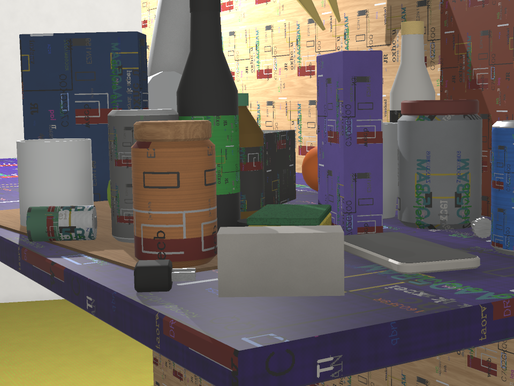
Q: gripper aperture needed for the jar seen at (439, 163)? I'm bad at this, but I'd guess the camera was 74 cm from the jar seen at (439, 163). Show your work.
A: Depth: about 85.9 cm
Edge pixels: (398, 164), (481, 164)
Size in the image = 481 - 398 = 83 px
Focal length: about 850 px
Physical size = depth * size in the image / focal length = 85.9 * 83 / 850 = 8.4 cm
